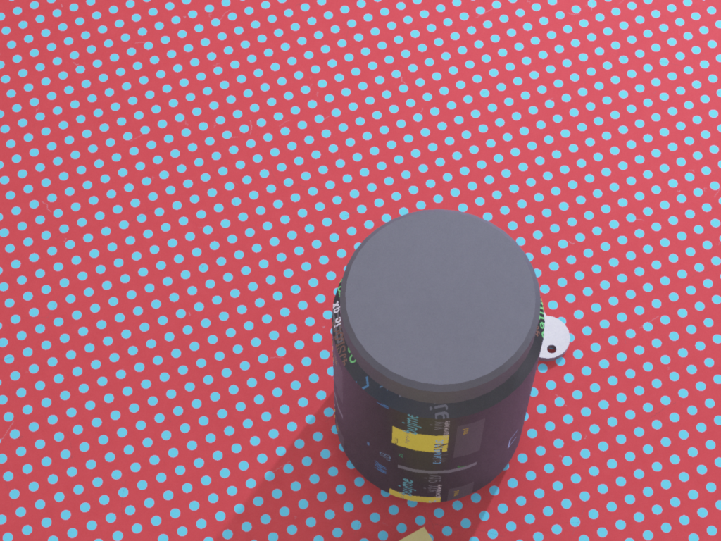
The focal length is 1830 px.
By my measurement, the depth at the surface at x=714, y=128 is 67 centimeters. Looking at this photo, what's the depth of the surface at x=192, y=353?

The camera is 63.1 centimeters from the surface at x=192, y=353.

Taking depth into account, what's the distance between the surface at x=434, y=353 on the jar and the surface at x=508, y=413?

It comes to 4.1 centimeters.

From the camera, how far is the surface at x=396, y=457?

57 centimeters from the camera.

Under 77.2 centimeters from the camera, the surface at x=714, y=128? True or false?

True.

